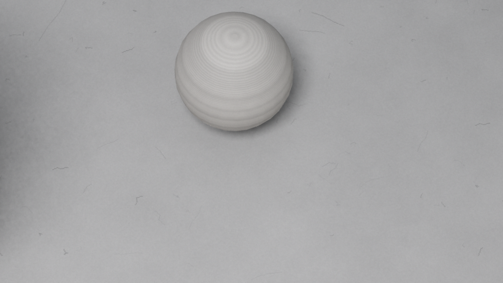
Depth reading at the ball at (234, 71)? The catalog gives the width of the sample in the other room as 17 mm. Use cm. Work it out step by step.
Actual size: about 4.2 cm
Edges: (181, 97), (287, 44)
Size in the image = sqrt((287 - 181)^2 + (97 - 44)^2) = 119 px
Focal length: about 1130 px
Depth = focal length * actual size / size in the image = 1130 * 4.2 / 119 = 39.9 cm
